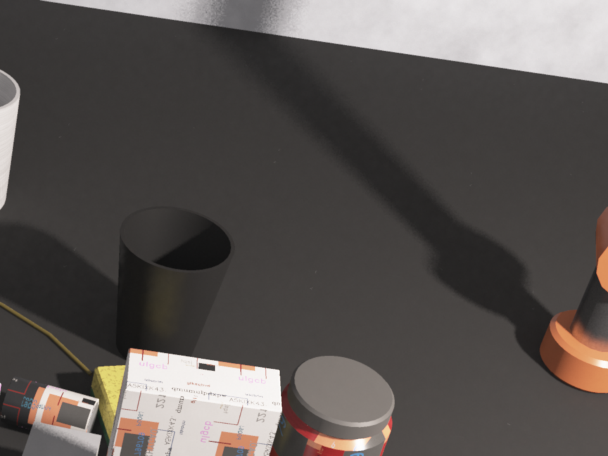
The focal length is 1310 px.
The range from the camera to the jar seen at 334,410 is 85.7 centimeters.
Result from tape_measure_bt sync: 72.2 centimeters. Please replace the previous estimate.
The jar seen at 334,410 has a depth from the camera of 72.2 centimeters.
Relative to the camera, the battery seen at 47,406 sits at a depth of 76.9 centimeters.
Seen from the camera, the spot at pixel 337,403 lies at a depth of 72.8 centimeters.
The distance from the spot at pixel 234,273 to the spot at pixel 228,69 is 33.9 centimeters.
